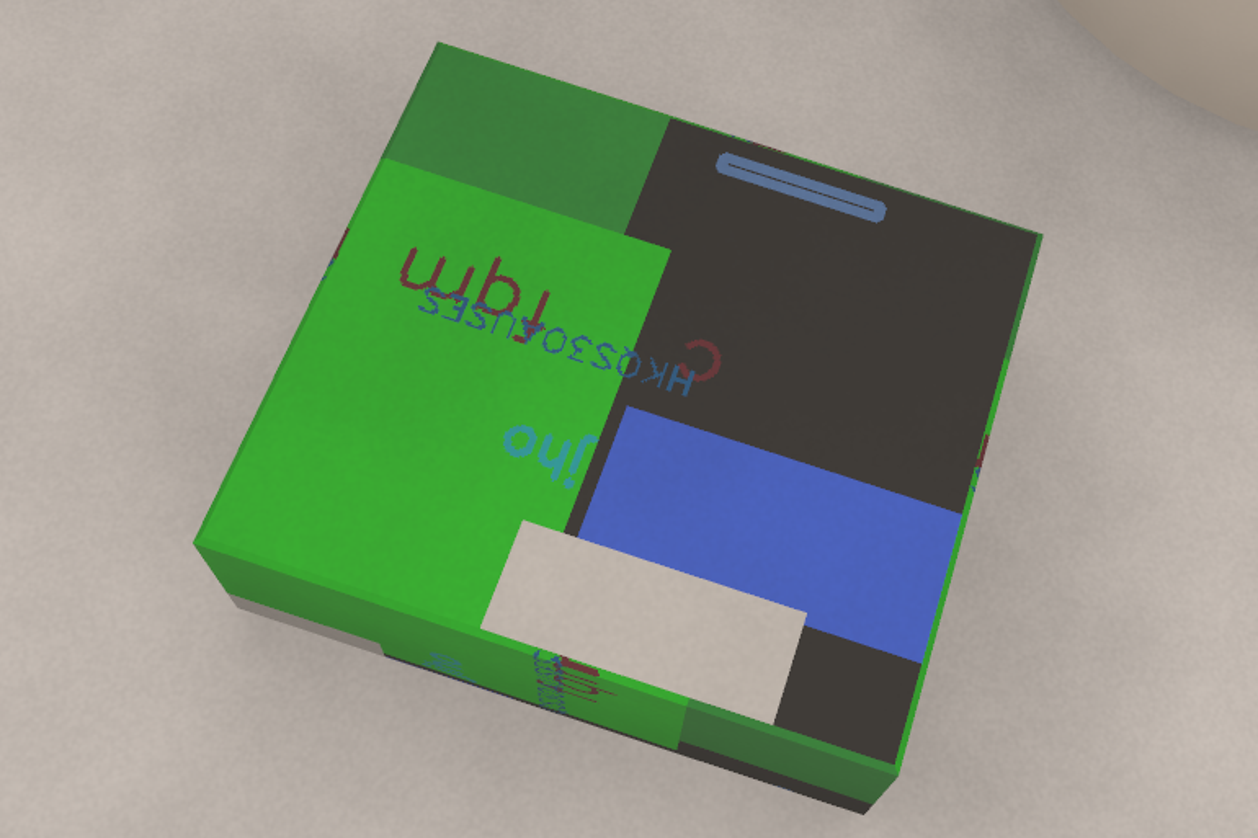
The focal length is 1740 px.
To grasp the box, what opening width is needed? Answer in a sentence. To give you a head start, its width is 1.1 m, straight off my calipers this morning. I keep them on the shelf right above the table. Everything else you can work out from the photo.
It looks closer to 0.079 m, so I'd double-check that 1.1 m.

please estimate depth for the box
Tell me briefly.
Looks like 0.197 m.

